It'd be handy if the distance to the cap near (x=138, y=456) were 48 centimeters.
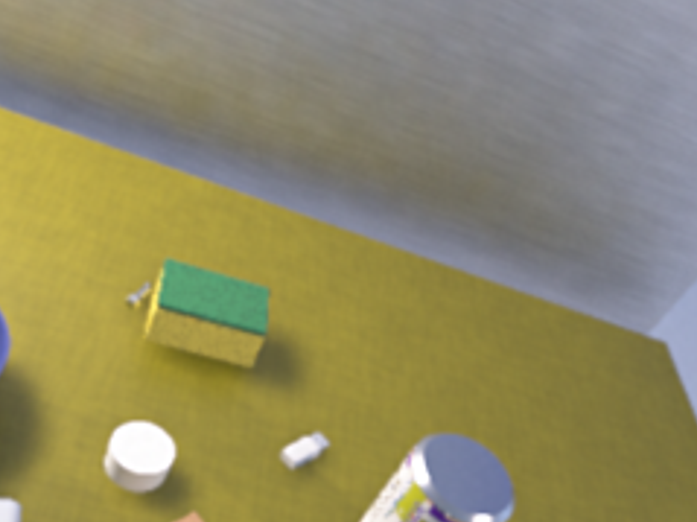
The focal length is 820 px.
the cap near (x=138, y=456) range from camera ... 51 centimeters
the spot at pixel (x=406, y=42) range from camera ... 79 centimeters
